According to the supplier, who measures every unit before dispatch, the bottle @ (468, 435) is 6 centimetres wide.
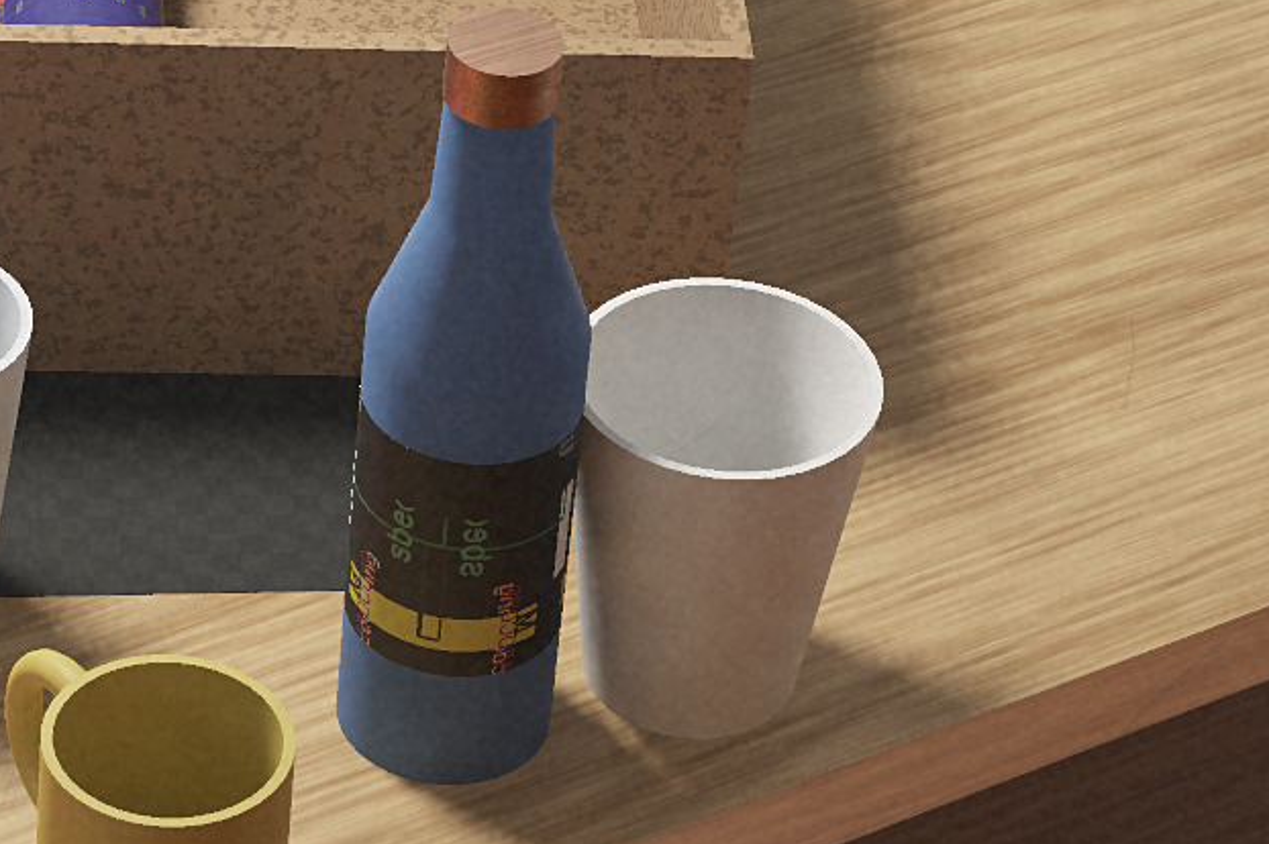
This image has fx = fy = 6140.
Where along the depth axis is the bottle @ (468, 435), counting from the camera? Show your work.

True size = 6.0 cm (given)
Opposite edges: (362, 386), (584, 405)
Size in the image = sqrt((584 - 362)**2 + (405 - 386)**2) = 223 px
Distance from the camera = focal length * true size / size in the image = 6140 * 6.0 / 223 = 165.2 cm
